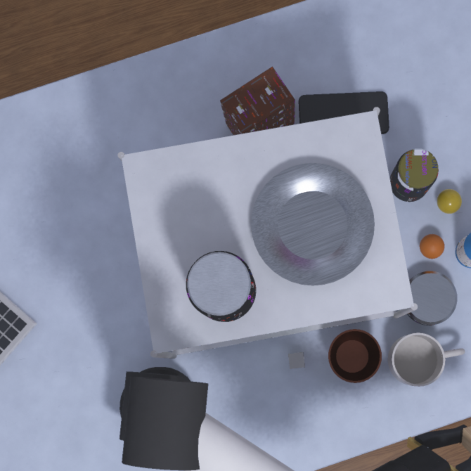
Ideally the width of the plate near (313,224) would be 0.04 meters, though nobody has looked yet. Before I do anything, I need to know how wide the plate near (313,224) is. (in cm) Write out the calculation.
Depth ≈ 157.6 cm
Endpoints: (269, 181), (356, 267)
Apparent size = √((356 - 269)² + (267 - 181)²) = 122 px
Focal length ≈ 1160 px
Real size = depth × apparent size / focal length = 157.6 × 122 / 1160 = 16.6 cm
